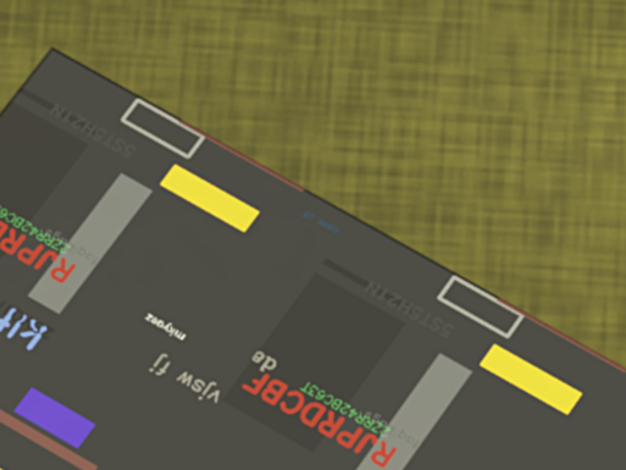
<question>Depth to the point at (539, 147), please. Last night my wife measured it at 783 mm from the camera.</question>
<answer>783 mm.</answer>
